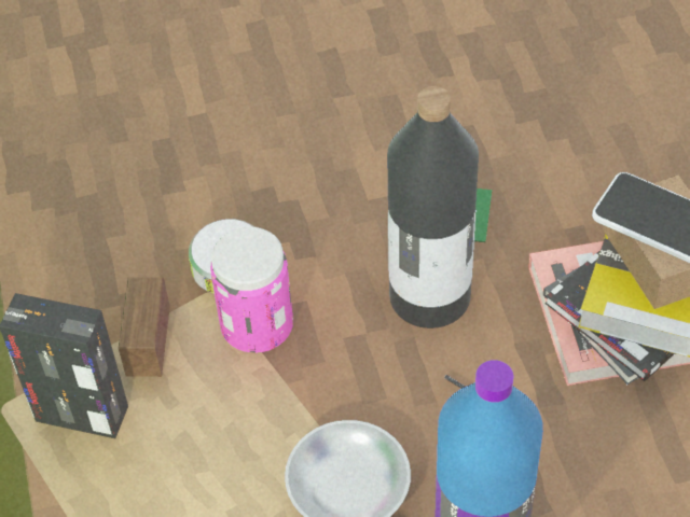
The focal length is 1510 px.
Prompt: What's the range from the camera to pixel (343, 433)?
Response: Approximately 5 ft.

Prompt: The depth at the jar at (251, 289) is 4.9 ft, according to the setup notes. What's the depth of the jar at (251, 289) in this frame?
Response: 4.9 ft from the camera.

